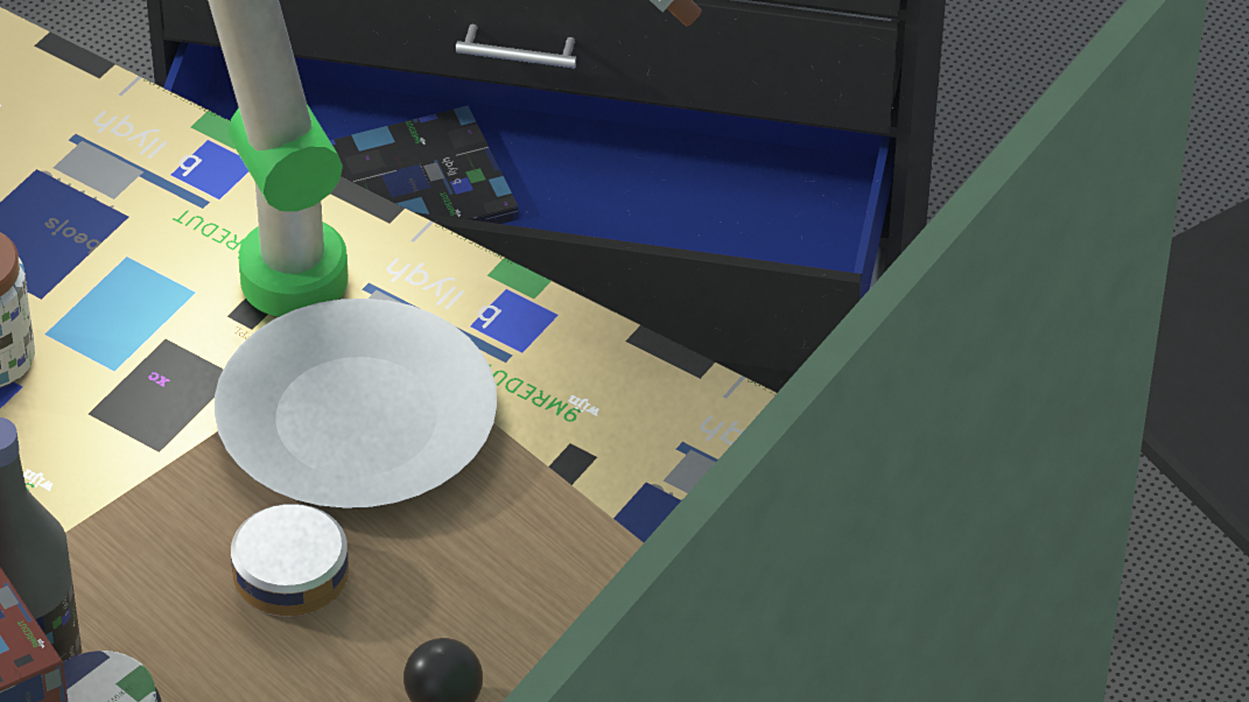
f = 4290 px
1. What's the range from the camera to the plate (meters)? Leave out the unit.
3.25
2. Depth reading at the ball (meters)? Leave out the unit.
3.02
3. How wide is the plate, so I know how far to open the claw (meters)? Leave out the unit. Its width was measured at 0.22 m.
0.22
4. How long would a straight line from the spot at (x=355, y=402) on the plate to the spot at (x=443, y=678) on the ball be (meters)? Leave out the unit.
0.33
